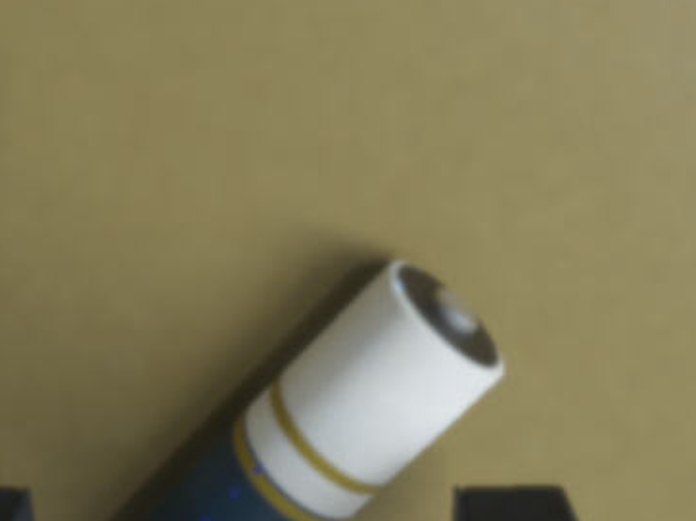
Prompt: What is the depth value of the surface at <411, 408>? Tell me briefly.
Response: Somewhere near 10.1 centimeters.

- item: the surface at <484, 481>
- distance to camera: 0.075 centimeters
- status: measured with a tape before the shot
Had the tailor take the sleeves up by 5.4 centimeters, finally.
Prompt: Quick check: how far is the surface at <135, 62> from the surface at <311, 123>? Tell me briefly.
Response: Estimated: 1.7 centimeters.

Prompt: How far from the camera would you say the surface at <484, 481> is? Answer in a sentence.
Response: About 12.2 centimeters, going by the photo. Is 0.075 centimeters a typo?

